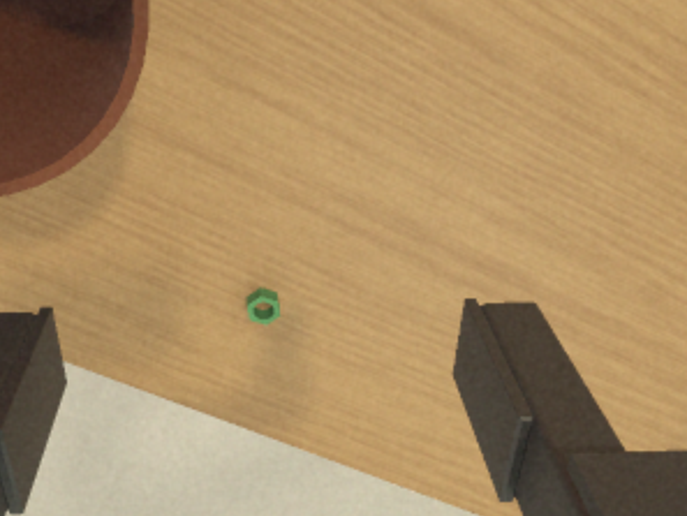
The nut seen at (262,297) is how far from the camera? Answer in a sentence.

The camera sees the nut seen at (262,297) at a depth of 27.4 cm.

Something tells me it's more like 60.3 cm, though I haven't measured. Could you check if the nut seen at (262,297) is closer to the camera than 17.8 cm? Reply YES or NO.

NO.

